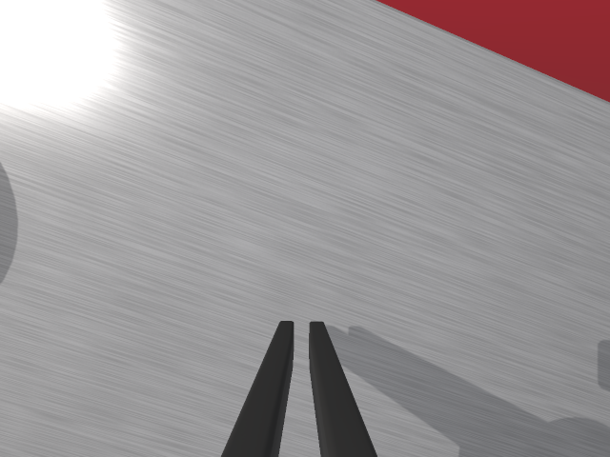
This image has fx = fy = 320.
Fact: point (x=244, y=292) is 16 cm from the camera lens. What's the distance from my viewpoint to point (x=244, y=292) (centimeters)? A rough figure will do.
16

